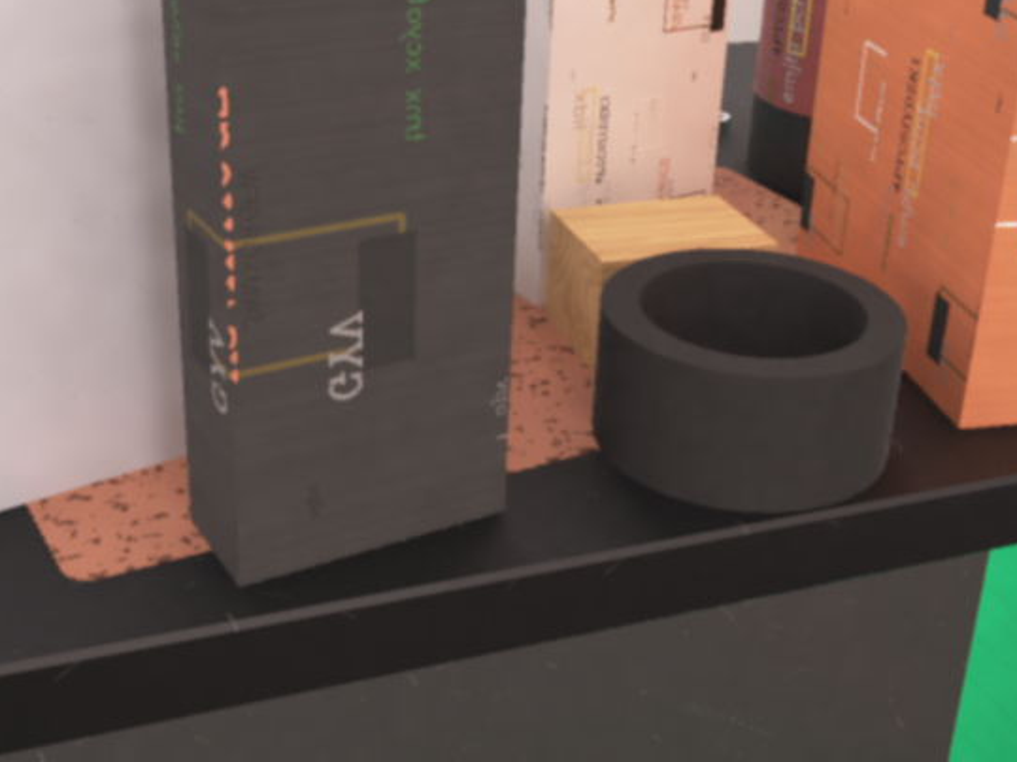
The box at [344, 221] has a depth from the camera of 416 millimeters.
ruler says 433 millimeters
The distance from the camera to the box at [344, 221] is 433 millimeters.
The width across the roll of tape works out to 100 millimeters.
